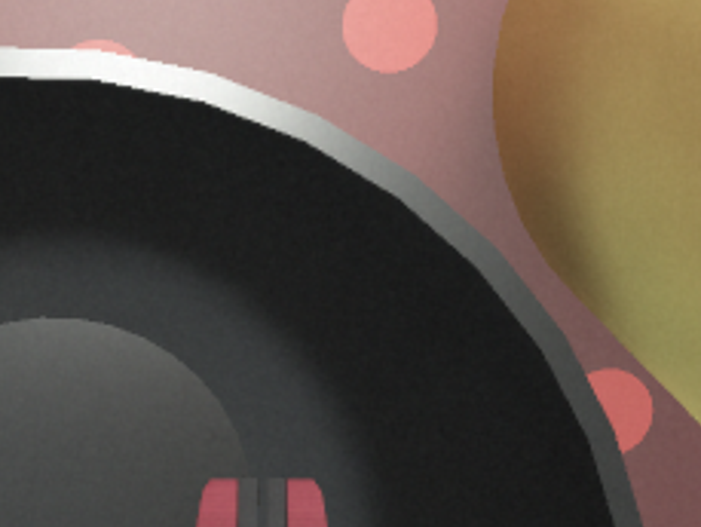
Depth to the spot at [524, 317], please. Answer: About 19.3 centimeters from the camera.
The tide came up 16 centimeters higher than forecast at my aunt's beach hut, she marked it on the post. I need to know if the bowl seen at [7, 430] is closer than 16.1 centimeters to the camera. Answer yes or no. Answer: no
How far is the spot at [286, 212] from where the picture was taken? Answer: I'd say 22.1 centimeters.
